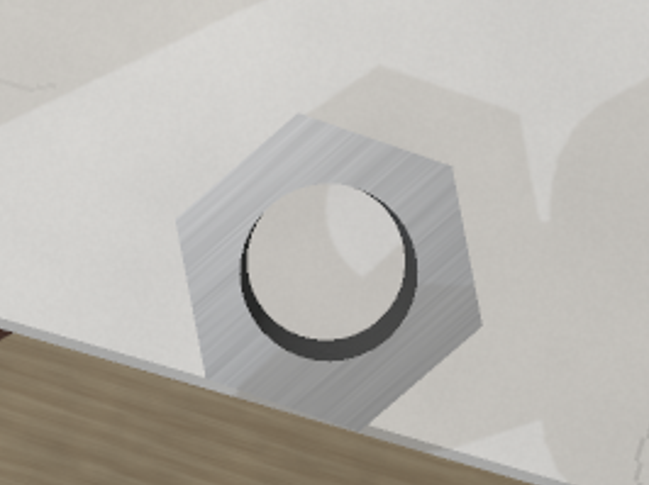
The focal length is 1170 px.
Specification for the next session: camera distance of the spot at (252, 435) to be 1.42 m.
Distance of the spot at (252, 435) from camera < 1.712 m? yep
